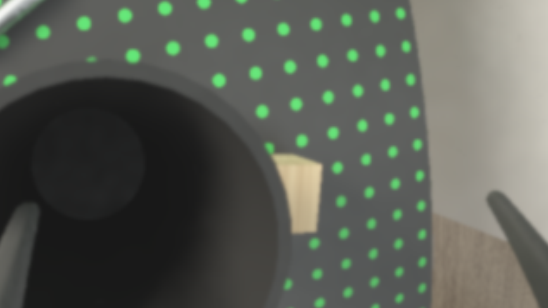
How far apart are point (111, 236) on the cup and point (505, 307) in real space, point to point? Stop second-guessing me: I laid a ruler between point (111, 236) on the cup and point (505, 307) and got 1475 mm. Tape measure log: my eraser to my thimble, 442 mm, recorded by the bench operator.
1475 mm
